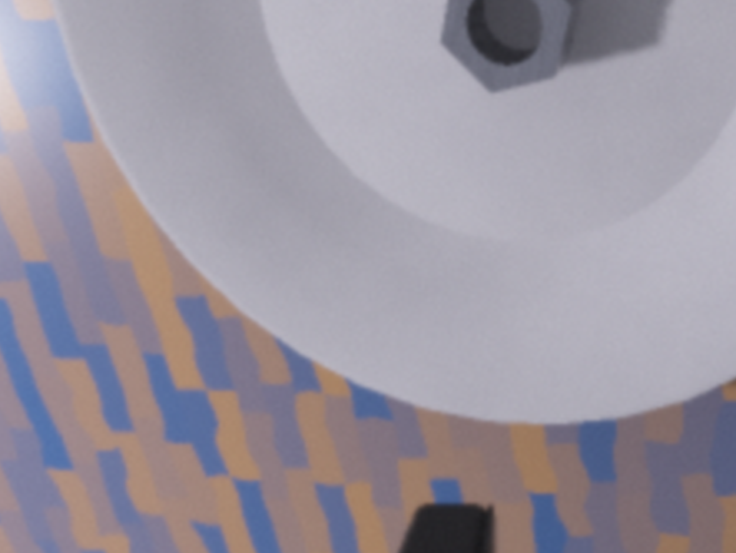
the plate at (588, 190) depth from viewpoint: 32cm.
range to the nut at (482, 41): 30cm.
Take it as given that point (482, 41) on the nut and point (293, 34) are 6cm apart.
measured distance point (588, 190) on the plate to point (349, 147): 7cm.
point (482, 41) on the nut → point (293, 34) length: 6cm.
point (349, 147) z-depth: 34cm.
